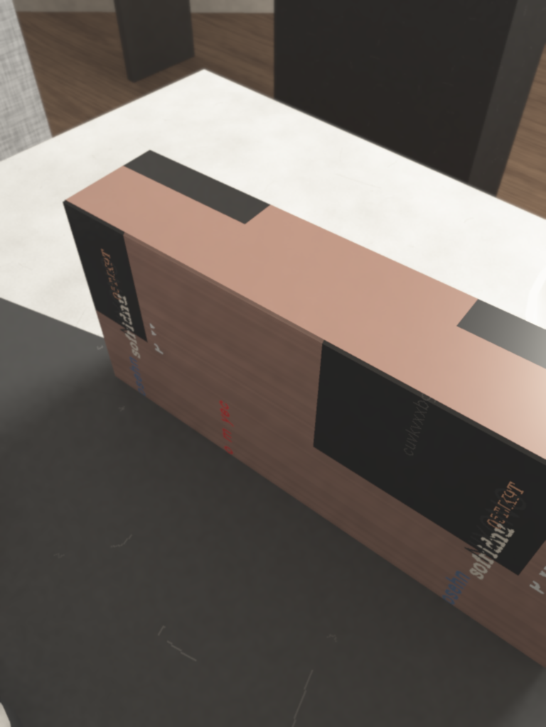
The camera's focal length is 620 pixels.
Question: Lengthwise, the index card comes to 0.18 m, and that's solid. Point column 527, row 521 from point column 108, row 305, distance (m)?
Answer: 0.151 m

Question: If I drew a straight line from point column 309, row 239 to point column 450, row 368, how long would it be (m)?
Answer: 0.058 m

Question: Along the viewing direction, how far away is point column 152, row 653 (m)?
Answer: 0.188 m

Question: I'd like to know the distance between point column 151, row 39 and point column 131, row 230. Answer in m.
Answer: 2.205 m

